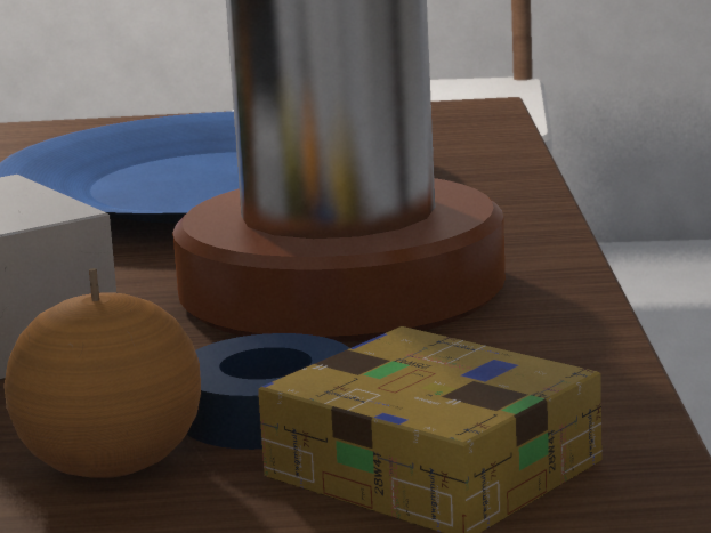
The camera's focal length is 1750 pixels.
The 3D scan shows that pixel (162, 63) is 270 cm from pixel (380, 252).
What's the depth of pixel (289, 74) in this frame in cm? In camera coordinates, pixel (289, 74) has a depth of 68.6 cm.
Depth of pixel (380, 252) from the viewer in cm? Seen from the camera, pixel (380, 252) lies at a depth of 68 cm.
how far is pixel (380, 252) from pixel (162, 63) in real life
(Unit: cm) Between pixel (162, 63) and pixel (380, 252), the distance is 270 cm.
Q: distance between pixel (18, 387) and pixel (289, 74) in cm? The segment joining pixel (18, 387) and pixel (289, 74) has a length of 19.1 cm.
